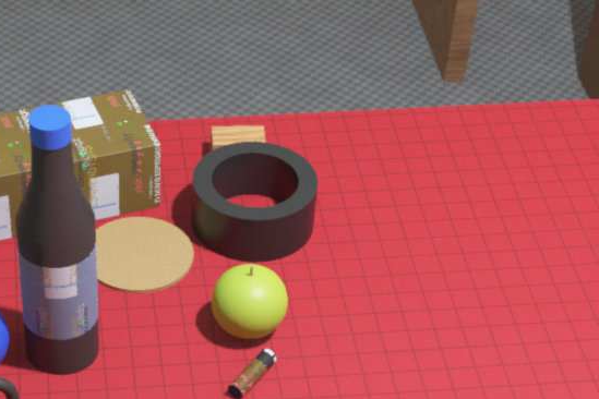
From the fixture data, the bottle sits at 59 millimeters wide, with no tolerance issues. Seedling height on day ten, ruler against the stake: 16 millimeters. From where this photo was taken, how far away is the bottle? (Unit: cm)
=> ~110.9 centimetres.
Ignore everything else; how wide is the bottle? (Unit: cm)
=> 5.9 centimetres.
